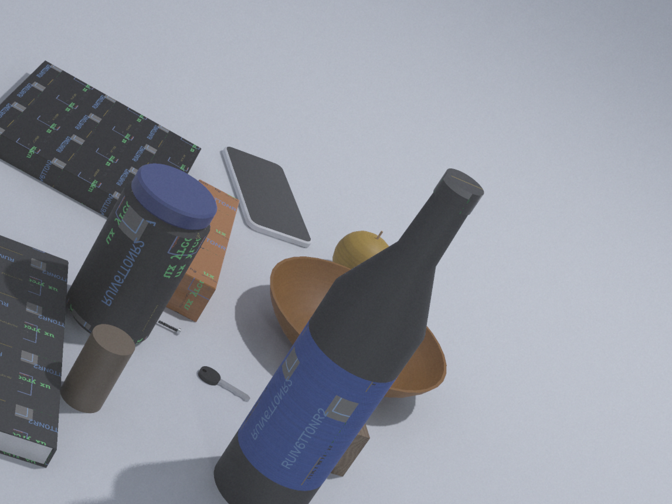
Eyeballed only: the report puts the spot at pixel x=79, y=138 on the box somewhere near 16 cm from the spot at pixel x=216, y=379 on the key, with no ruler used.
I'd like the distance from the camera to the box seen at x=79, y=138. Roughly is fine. 129 cm.
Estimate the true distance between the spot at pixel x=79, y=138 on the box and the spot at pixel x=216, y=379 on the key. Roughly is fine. 32 cm.
